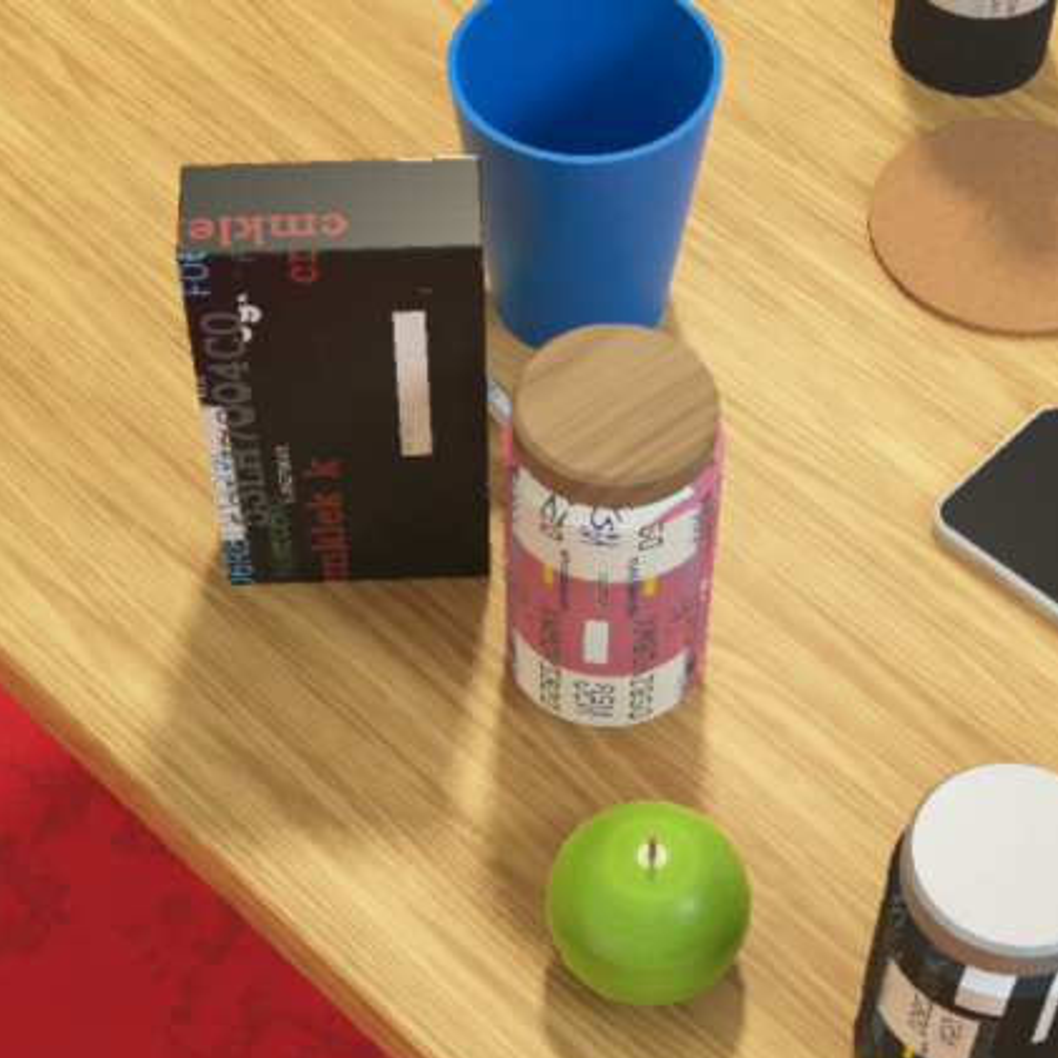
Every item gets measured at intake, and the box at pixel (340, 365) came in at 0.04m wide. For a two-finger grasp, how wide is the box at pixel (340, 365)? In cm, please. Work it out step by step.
Real span ≈ 4.0 cm (from the question)
So the width is 4.0 cm.
